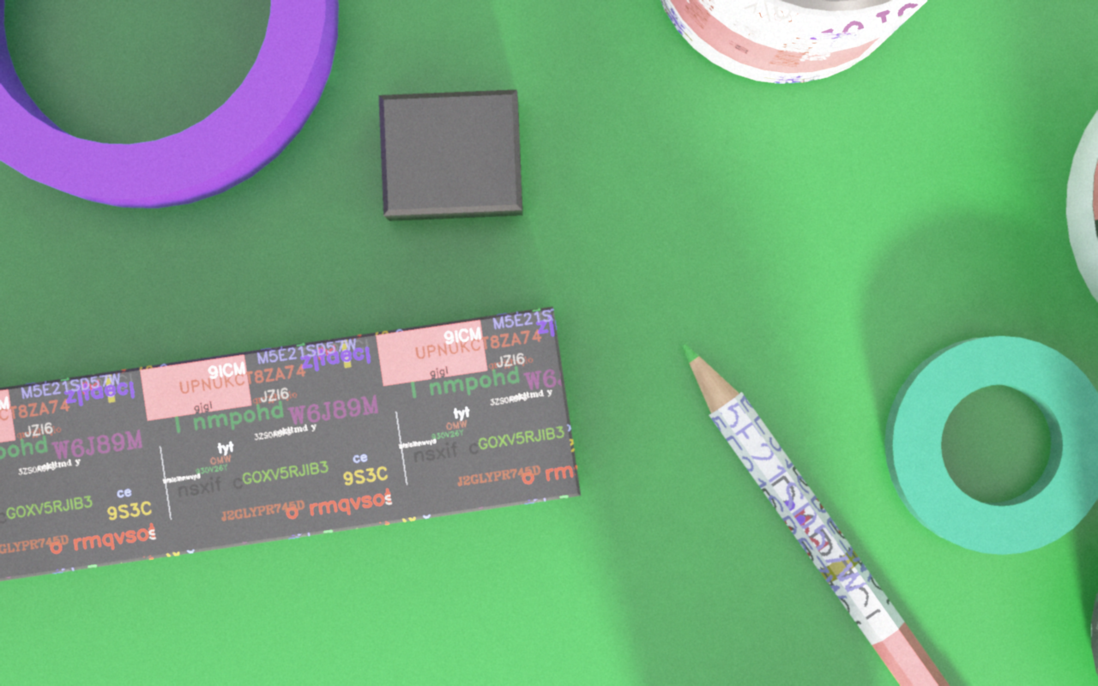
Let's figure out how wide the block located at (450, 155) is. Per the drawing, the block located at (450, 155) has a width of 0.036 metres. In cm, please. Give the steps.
Real size = 3.6 cm (given)
Answer: 3.6 cm
